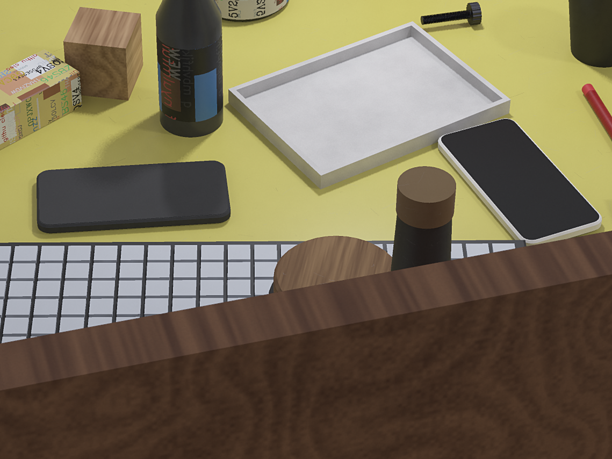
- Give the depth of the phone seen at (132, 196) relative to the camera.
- 1.433 m
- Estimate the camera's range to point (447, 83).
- 1.56 m
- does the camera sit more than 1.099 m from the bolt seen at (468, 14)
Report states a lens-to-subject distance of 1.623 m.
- yes
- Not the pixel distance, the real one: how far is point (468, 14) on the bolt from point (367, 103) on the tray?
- 0.147 m
